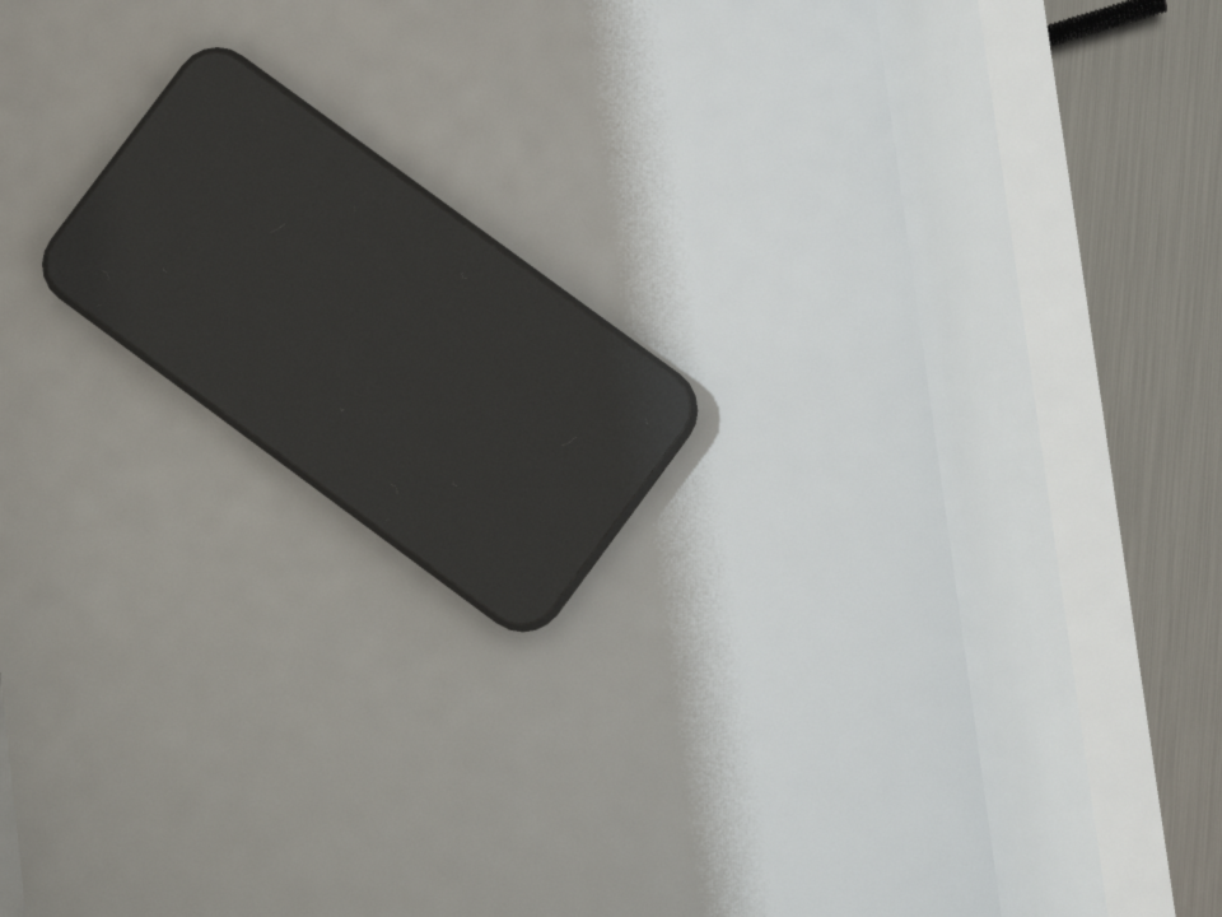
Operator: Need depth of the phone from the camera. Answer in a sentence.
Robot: The camera is separated from the phone by 72.6cm.
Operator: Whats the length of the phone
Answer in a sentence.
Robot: The true length of the phone, not its pixel size, is 15.7cm.
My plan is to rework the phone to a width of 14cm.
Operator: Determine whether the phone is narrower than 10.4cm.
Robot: Yes
